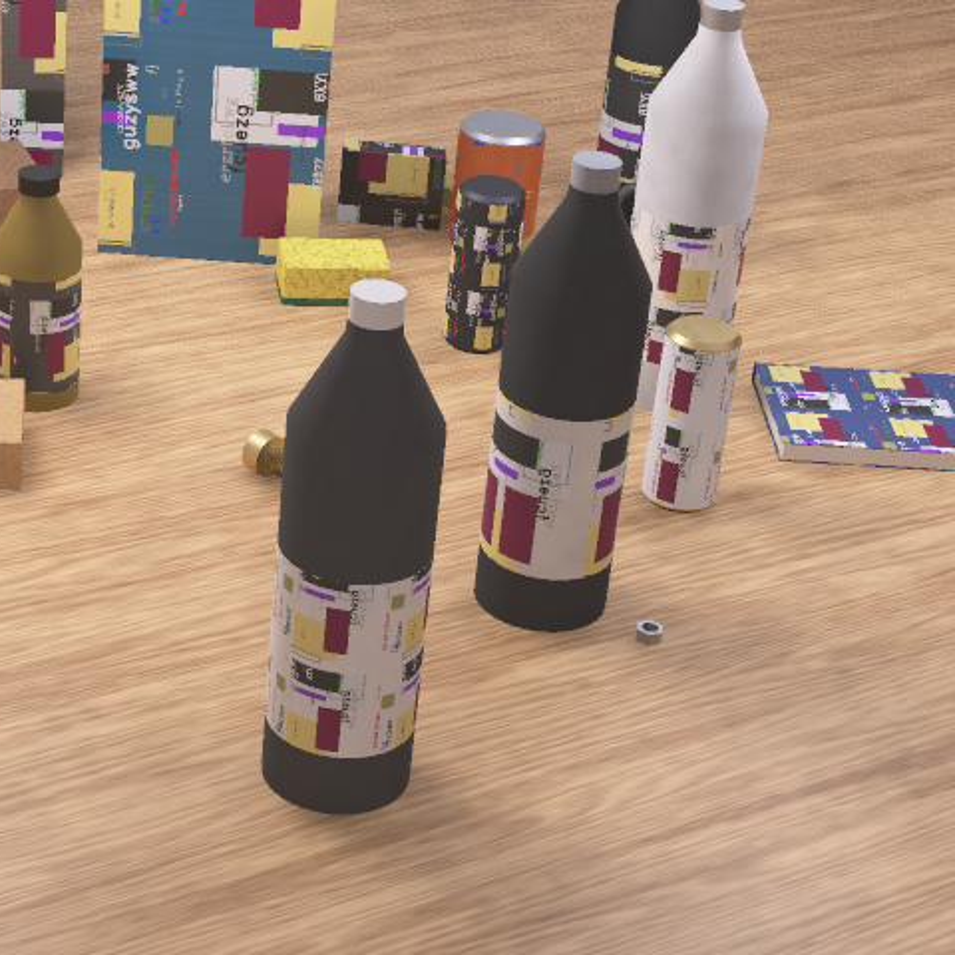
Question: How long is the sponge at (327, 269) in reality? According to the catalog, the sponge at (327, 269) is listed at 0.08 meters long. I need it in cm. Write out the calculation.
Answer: Real size = 8.0 cm, as given
There's nothing to calculate: the length is 8.0 cm.
